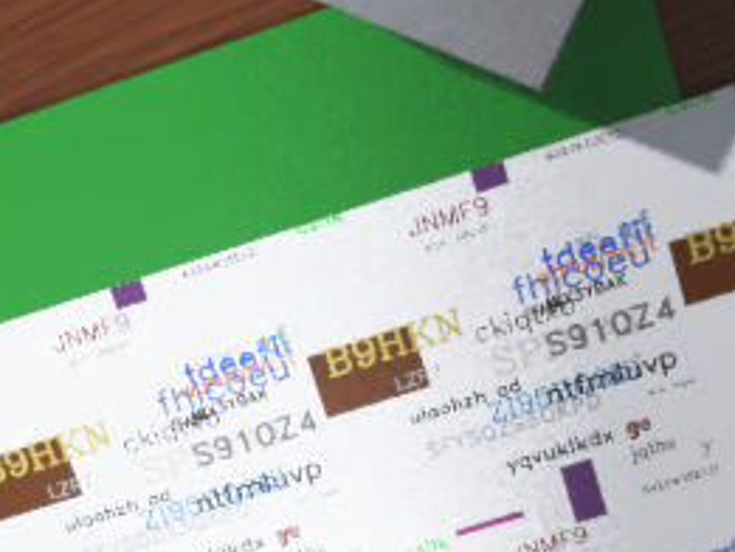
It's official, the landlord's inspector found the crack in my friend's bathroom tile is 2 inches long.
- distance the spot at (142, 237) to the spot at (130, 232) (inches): 0.1
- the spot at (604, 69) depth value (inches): 13.9
